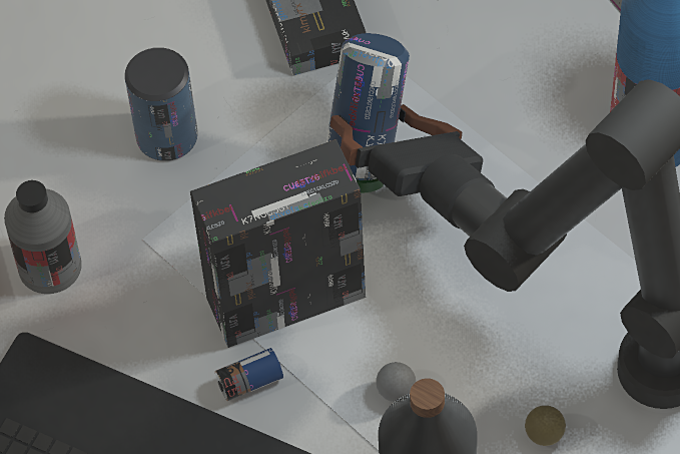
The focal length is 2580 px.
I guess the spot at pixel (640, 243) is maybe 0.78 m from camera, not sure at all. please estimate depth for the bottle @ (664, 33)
2.49 m
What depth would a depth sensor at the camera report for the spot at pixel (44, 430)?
2.55 m
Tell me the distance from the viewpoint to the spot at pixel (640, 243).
2.36 m
